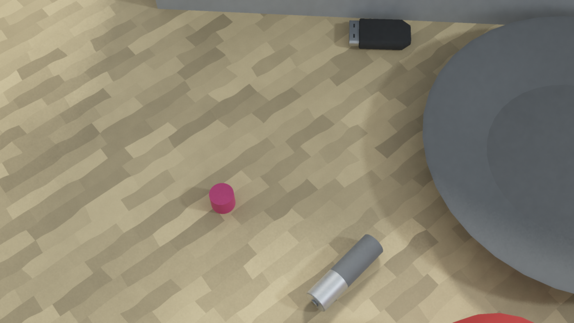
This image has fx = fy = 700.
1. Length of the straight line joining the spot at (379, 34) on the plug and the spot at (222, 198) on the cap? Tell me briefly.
Estimated: 16.6 cm.
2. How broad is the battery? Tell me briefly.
1.4 cm wide.
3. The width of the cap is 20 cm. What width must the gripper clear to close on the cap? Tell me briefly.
It looks closer to 1.5 cm, so I'd double-check that 20 cm.
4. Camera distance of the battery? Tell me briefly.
It's roughly 39.1 cm from the lens.
